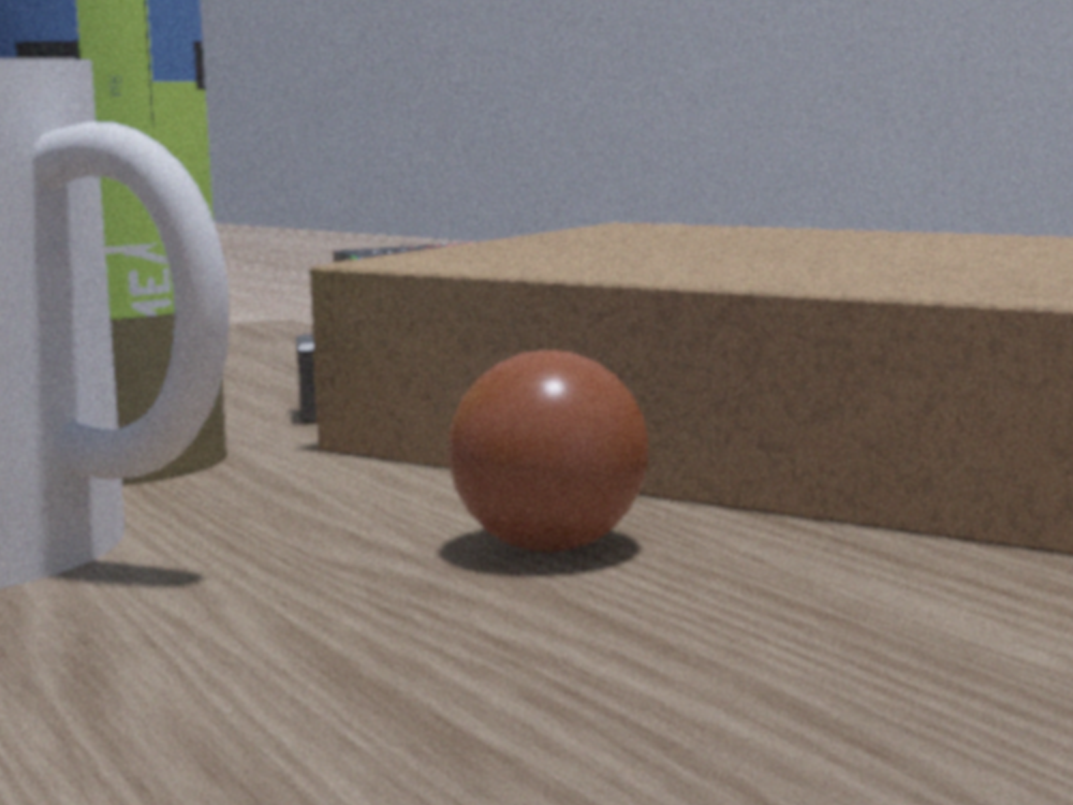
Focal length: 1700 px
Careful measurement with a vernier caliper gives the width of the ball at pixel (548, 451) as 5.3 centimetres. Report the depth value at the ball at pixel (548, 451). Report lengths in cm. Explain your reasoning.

True span = 5.3 cm (as stated)
Edges: (449, 450), (647, 450)
Apparent span = 647 - 449 = 198 px
Depth = focal length * true span / apparent span = 1700 * 5.3 / 198 = 45.5 cm
